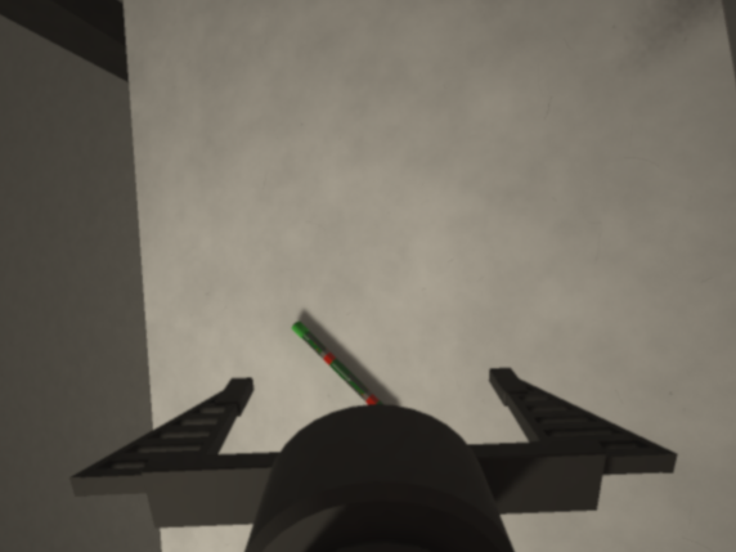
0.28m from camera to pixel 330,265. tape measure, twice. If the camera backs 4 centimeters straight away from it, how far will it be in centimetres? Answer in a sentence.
That comes to 32 centimeters.
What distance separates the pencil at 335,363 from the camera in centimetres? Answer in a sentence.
That's 26.8 centimeters.
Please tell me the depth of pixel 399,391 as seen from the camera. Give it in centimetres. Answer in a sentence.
That's 25.8 centimeters.
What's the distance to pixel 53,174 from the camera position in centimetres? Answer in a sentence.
That's 142.5 centimeters.
